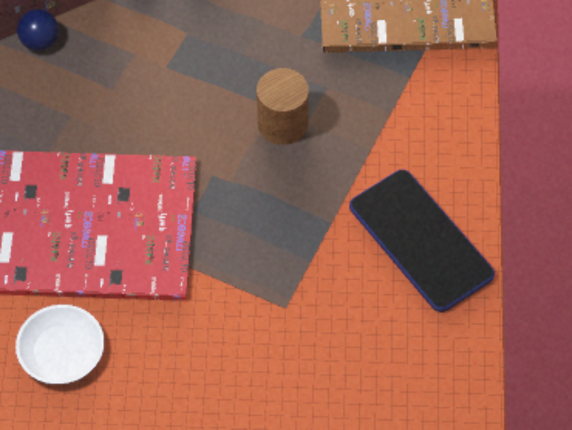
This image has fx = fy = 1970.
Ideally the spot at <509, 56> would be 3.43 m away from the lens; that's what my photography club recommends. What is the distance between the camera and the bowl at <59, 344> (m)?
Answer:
1.85 m
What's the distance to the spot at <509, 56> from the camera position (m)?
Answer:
3.09 m
